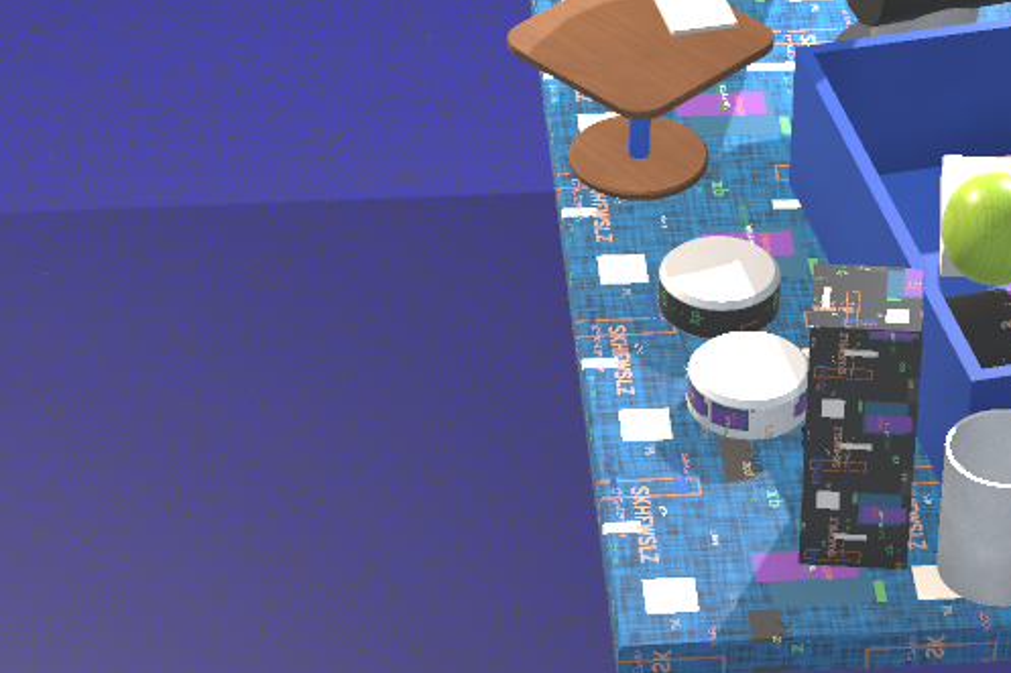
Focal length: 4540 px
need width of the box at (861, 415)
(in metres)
0.07 m

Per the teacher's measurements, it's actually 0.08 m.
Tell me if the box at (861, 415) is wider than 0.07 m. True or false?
true

